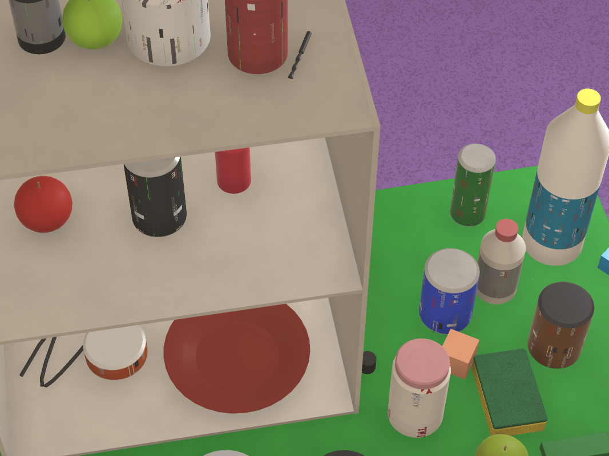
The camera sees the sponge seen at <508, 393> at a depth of 180 cm.
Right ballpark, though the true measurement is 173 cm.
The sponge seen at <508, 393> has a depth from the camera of 173 cm.
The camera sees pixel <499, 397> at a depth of 173 cm.
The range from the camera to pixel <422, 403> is 165 cm.
